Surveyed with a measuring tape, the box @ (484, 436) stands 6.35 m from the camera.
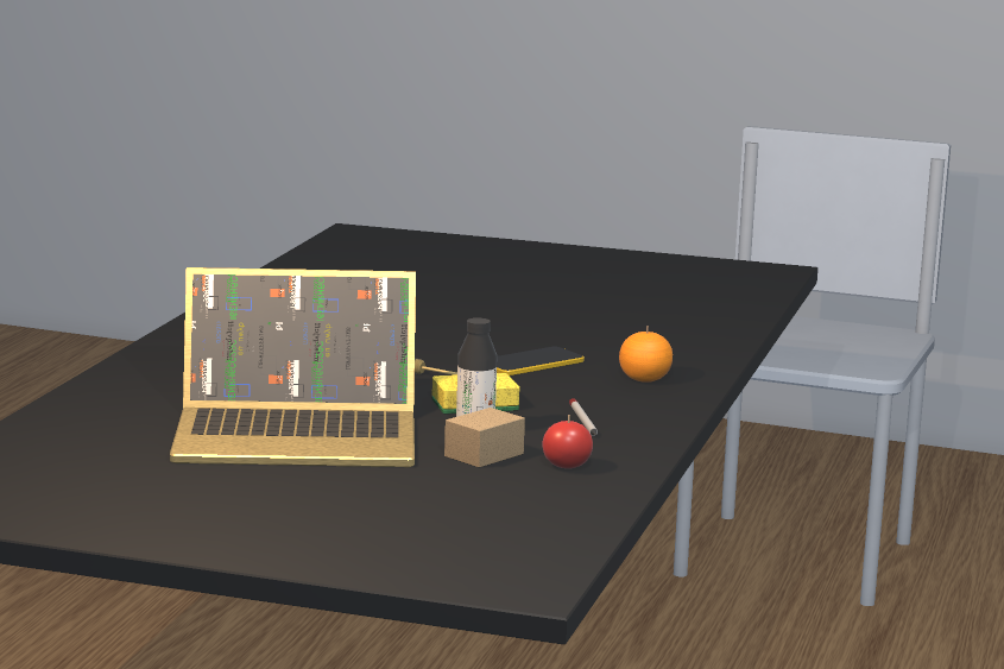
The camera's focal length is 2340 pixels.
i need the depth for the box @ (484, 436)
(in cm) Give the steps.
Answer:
Depth = 635.0 cm, as given
No estimate is needed, so the answer is 635.0 cm.
